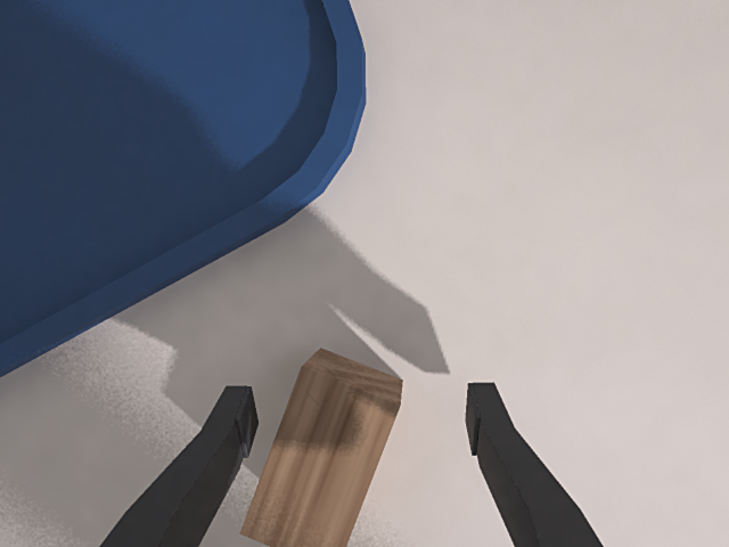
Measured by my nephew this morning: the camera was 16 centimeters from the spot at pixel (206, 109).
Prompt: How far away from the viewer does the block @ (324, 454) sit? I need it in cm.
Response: 13.5

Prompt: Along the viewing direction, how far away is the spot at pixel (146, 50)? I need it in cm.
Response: 16.1

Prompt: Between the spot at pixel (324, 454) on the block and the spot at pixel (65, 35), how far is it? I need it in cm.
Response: 15.7

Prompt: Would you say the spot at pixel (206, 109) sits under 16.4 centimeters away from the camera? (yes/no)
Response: yes

